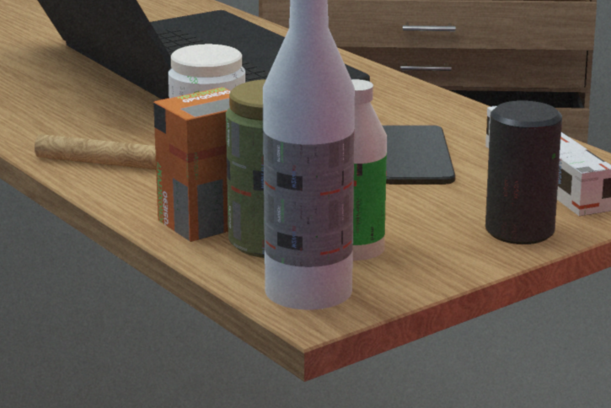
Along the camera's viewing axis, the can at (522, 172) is 1.38m out.
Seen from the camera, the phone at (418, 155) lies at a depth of 1.6m.
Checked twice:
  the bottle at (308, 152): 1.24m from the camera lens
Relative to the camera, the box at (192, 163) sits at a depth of 1.4m.
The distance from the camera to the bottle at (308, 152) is 1.24m.
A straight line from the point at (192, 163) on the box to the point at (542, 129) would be 0.32m long.
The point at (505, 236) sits 1.42m from the camera.
